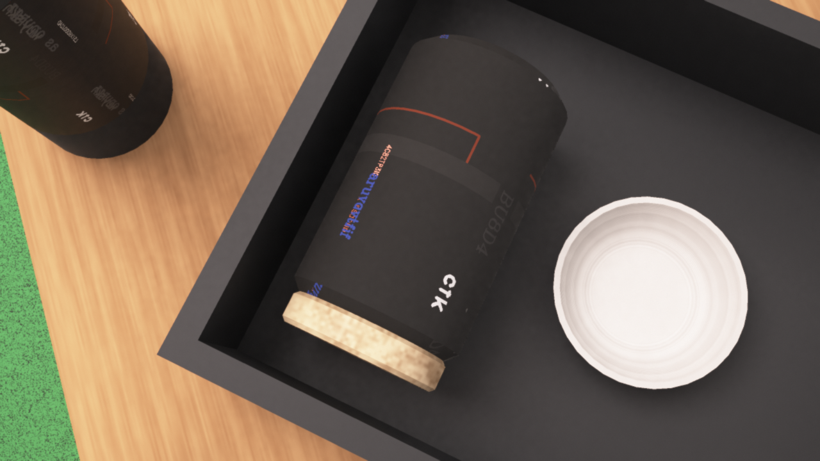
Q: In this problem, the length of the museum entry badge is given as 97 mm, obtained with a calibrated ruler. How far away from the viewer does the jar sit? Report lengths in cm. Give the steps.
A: Real size: about 14.7 cm
Edge pixels: (356, 356), (507, 49)
Apparent size = sqrt((507 - 356)^2 + (356 - 49)^2) = 342 px
Focal length: about 780 px
Distance = focal length * real size / apparent size = 780 * 14.7 / 342 = 33.5 cm
